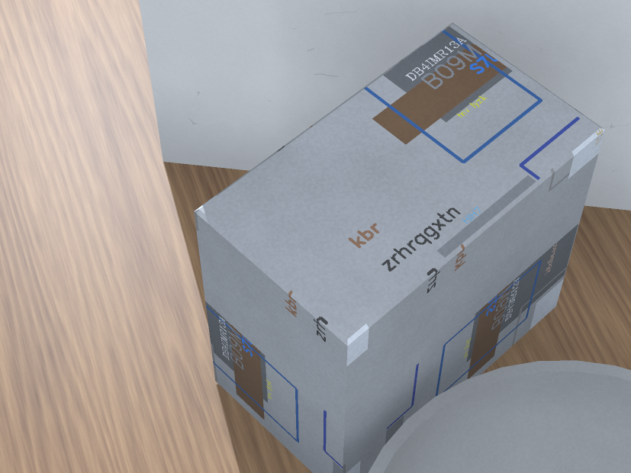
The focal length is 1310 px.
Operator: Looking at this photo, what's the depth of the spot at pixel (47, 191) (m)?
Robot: 0.374 meters
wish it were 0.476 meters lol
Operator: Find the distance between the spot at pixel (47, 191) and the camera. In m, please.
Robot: 0.374 meters
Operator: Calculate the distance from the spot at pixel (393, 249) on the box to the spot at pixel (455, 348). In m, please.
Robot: 0.048 meters
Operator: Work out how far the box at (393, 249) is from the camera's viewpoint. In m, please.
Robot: 0.271 meters
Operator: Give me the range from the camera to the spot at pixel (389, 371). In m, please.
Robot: 0.285 meters
